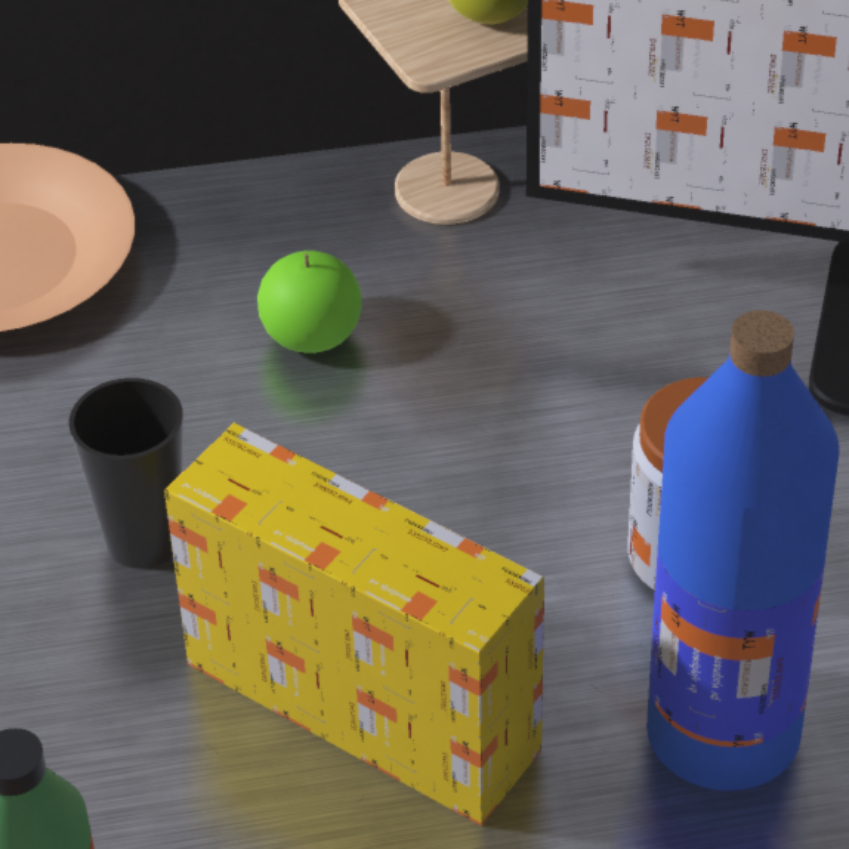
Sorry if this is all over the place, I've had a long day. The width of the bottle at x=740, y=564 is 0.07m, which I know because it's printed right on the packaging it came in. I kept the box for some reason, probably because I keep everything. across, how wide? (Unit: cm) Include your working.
Actual size = 7.0 cm (your figure)
So the width is 7.0 cm.
